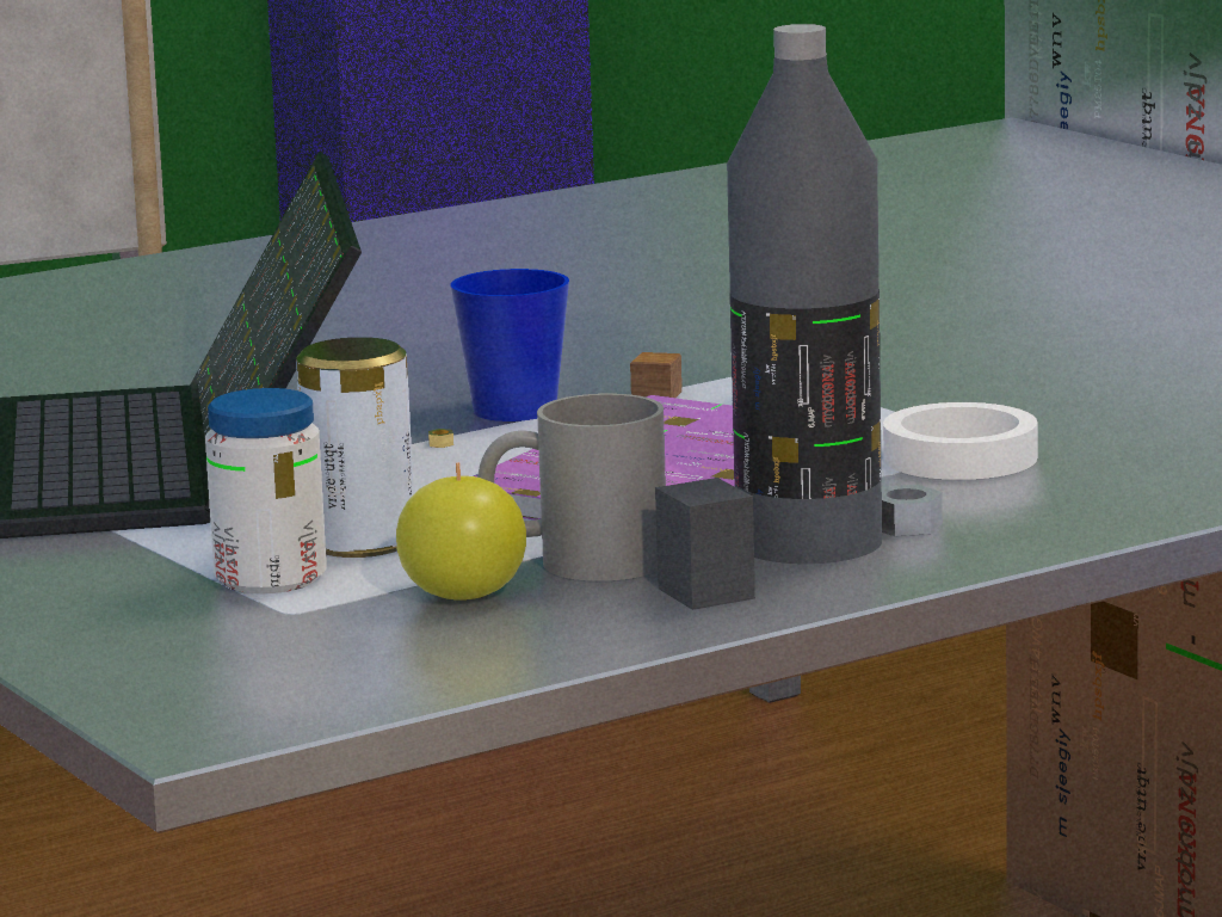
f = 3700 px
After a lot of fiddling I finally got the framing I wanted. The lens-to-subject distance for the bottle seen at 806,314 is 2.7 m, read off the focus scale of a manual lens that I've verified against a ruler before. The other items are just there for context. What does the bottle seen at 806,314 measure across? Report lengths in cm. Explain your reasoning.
Distance from the camera ≈ 270.0 cm (from the question)
Opposite edges: (731, 294), (879, 292)
Size in the image = √((879 - 731)² + (294 - 292)²) = 148 px
Physical size = distance from the camera · size in the image / focal length = 270.0 · 148 / 3700 = 10.8 cm
